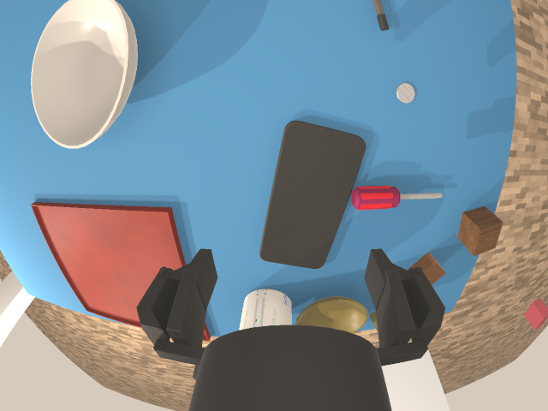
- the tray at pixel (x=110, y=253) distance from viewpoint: 29.1cm.
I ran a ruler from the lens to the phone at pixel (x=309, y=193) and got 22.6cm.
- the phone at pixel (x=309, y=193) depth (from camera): 22.6cm.
